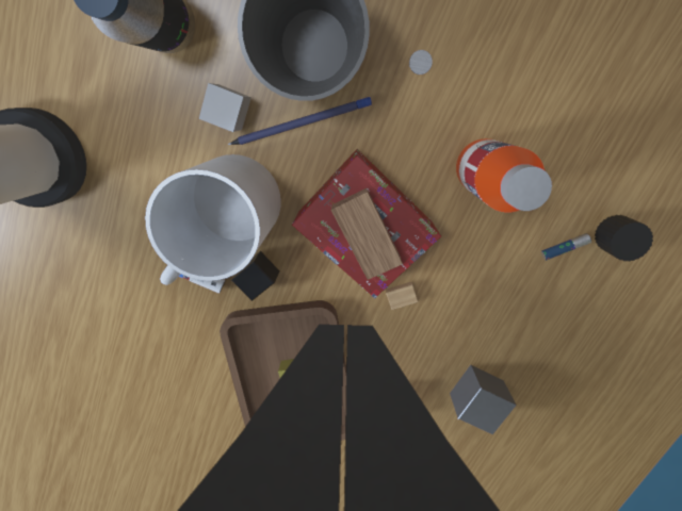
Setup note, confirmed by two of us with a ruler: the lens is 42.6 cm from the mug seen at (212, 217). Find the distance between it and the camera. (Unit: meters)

Depth: 0.426 meters.

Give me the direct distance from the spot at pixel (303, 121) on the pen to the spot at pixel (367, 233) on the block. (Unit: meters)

Straight line: 0.12 meters.

